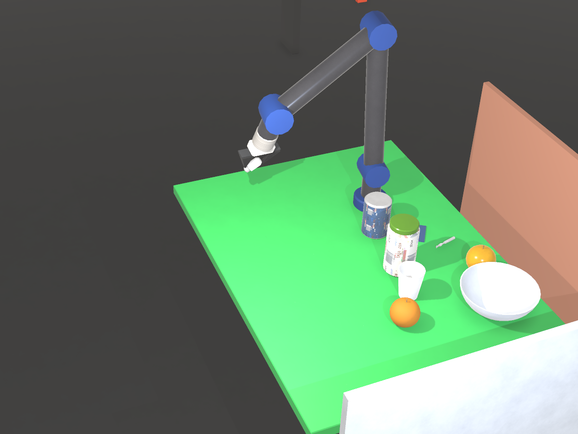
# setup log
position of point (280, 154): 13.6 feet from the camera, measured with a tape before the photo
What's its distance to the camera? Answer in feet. 13.6 feet
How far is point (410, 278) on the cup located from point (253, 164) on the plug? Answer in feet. 1.7 feet
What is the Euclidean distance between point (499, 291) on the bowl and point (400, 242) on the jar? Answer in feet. 0.9 feet
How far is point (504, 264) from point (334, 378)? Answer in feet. 1.8 feet
